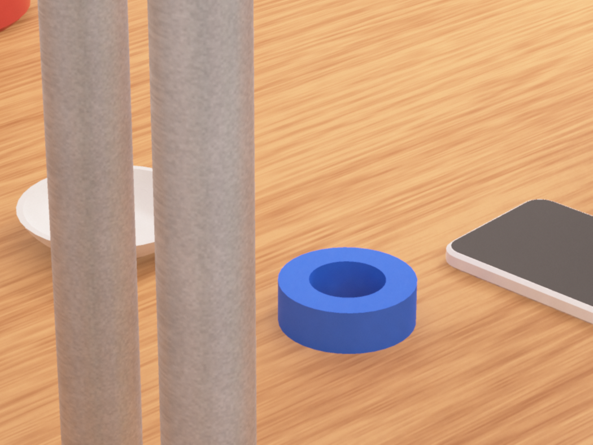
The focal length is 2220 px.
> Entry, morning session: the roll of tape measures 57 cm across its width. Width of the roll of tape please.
That 57 cm doesn't fit this picture. I'd estimate 57 millimeters.
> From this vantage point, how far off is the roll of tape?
906 millimeters
